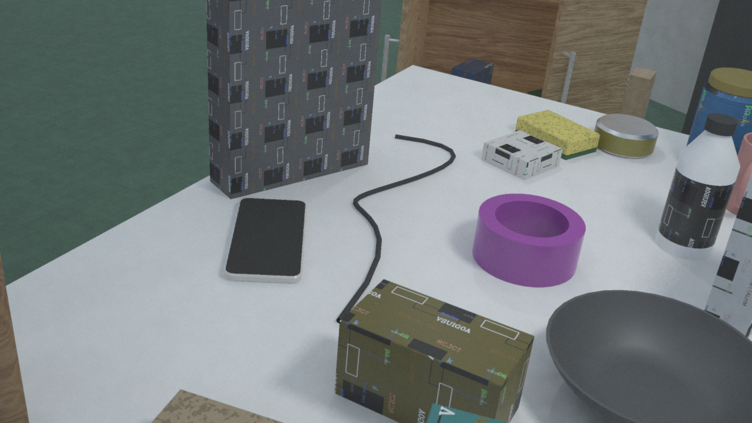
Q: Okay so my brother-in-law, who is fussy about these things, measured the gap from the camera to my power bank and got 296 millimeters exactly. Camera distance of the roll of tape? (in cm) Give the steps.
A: True size ≈ 10.6 cm
Edge pixels: (475, 230), (581, 251)
Size in pixels = √((581 − 475)² + (251 − 230)²) = 108 px
Focal length ≈ 800 px
Distance from the camera = focal length × true size / size in pixels = 800 × 10.6 / 108 = 78.5 cm
